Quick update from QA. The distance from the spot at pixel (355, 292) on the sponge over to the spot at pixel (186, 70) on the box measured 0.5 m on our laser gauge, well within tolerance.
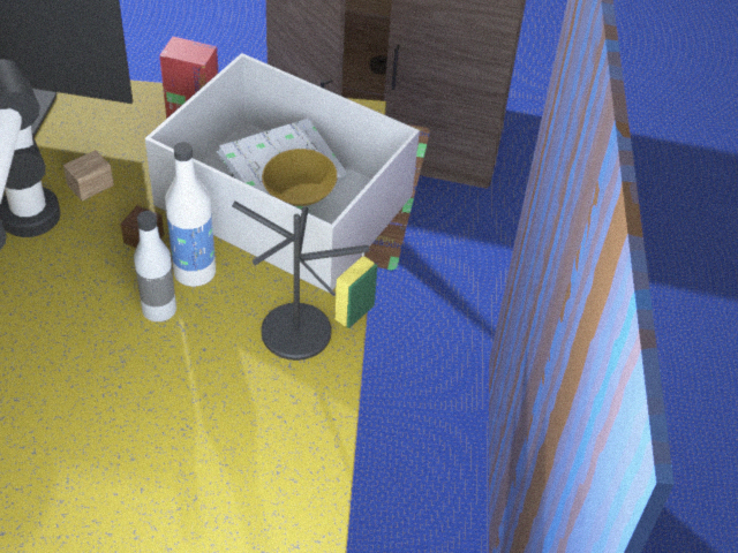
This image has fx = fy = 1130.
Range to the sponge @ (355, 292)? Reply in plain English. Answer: That's 1.4 m.
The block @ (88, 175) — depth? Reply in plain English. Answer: That's 1.6 m.
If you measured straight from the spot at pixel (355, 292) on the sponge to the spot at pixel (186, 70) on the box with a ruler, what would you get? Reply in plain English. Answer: 0.5 m
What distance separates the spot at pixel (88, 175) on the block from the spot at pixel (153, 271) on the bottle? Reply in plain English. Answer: 0.3 m
